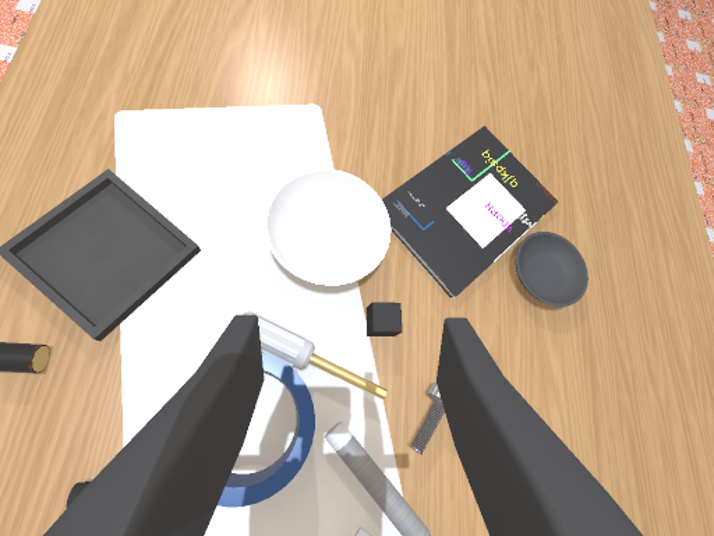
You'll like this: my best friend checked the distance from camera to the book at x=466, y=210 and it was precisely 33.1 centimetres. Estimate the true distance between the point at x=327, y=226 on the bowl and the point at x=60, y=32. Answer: 27.8 centimetres
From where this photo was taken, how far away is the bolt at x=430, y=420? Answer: 26.2 centimetres
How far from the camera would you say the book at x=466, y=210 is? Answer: 33.1 centimetres
